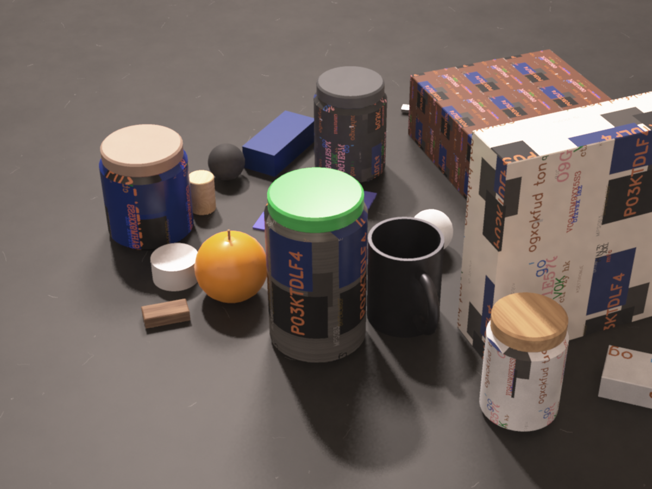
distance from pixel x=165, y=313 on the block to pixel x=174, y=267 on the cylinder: 55 mm
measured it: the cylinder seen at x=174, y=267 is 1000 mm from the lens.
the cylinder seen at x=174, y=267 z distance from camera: 1000 mm
